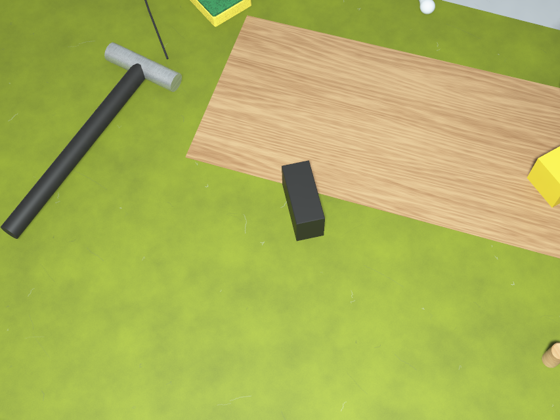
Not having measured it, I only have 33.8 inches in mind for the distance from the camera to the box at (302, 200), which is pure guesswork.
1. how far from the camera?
around 33.9 inches
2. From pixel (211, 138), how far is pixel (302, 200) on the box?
around 6.9 inches
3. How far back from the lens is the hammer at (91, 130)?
around 37.1 inches
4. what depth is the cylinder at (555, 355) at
around 30.9 inches
